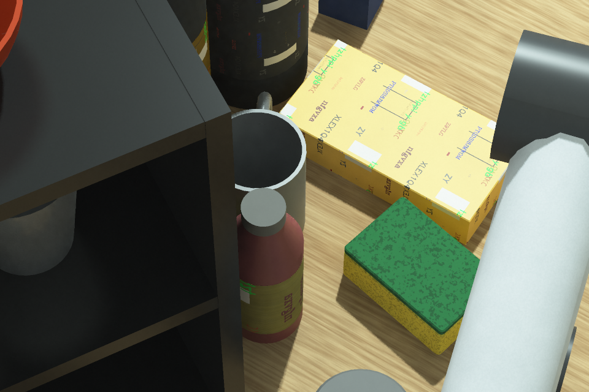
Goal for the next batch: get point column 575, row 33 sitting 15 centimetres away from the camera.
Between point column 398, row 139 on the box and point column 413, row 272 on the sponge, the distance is 12 centimetres.
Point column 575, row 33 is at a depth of 139 centimetres.
